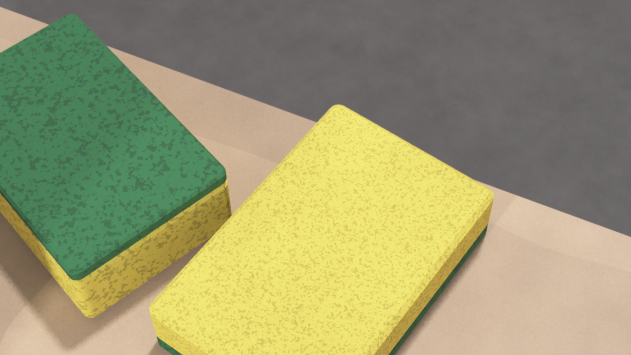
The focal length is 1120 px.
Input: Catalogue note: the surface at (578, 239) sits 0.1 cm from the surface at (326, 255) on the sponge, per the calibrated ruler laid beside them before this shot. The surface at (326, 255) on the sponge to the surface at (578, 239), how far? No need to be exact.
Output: That 0.1 cm doesn't fit this picture. I'd estimate 0.1 m.
